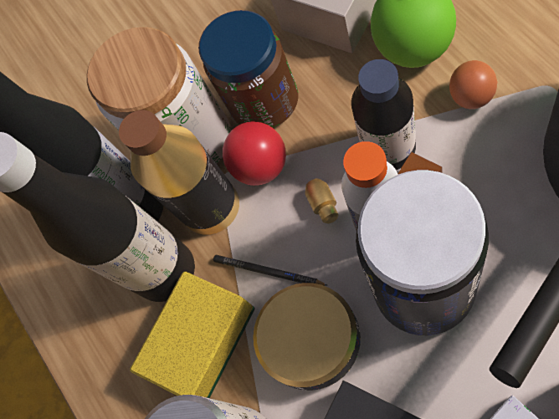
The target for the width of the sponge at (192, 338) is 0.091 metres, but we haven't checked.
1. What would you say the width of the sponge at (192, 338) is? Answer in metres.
around 0.067 metres
